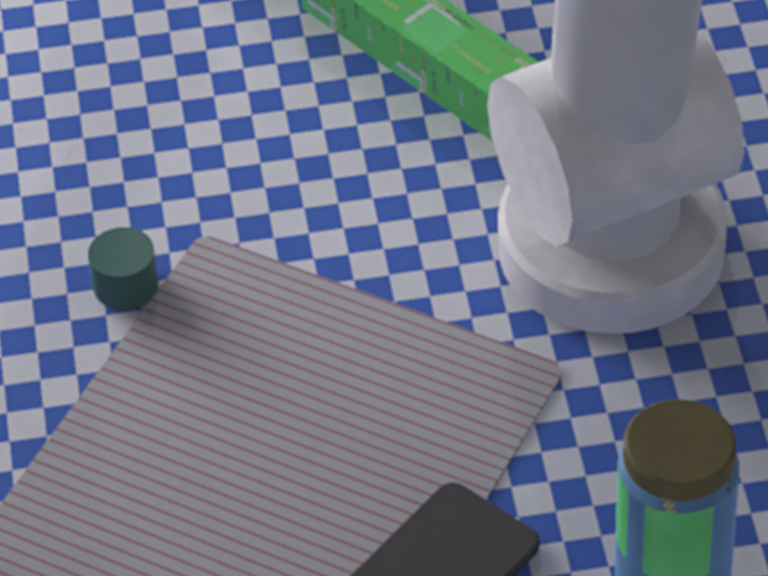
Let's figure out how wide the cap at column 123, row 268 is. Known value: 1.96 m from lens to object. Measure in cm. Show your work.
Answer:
Distance from the camera ≈ 196.0 cm (given)
Opposite edges: (91, 272), (155, 263)
Size in the image = √((155 - 91)² + (272 - 263)²) = 65 px
Focal length ≈ 3130 px
Actual size = distance from the camera × size in the image / focal length = 196.0 × 65 / 3130 = 4.1 cm
